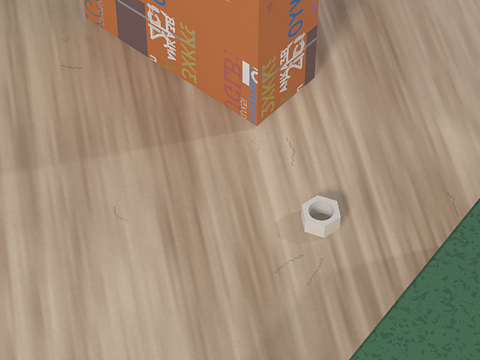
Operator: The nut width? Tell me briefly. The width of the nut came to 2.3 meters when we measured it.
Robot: Roughly 0.01 meters. The 2.3 meters figure must have the wrong number or unit.
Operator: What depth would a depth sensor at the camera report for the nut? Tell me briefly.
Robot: The depth is 0.41 meters.
